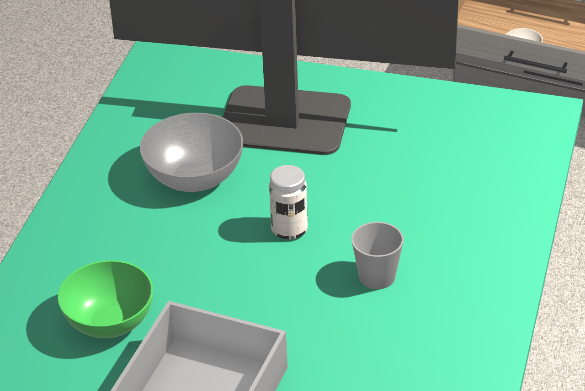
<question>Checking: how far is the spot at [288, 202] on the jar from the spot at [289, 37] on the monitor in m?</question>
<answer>Somewhere around 0.31 m.</answer>
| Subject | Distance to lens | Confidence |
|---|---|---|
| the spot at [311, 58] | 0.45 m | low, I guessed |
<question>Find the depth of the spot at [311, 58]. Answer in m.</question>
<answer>About 4.35 m from the camera.</answer>
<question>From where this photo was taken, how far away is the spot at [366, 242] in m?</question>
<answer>It's about 2.45 m away.</answer>
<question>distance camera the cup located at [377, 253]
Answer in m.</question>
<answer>It's about 2.46 m away.</answer>
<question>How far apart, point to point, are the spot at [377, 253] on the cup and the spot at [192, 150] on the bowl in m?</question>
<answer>approx 0.42 m</answer>
